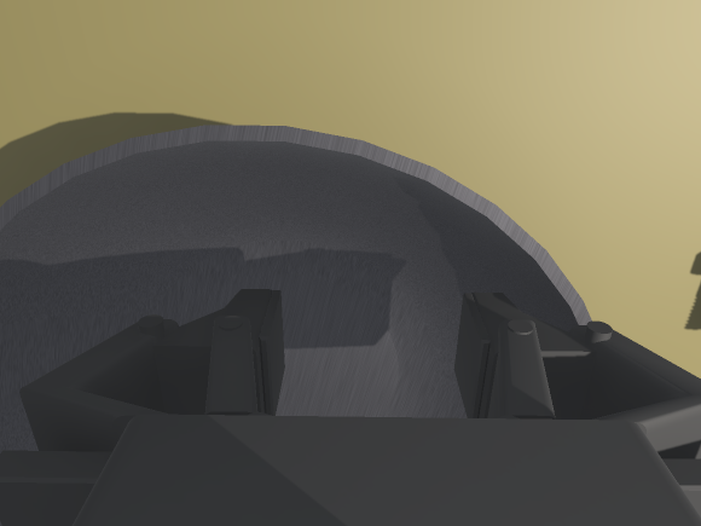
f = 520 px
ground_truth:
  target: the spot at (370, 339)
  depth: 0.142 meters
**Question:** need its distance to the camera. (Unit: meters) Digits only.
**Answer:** 0.142

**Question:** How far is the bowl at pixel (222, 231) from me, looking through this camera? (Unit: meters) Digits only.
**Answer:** 0.126

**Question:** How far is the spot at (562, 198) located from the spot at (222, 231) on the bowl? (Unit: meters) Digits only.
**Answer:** 0.083

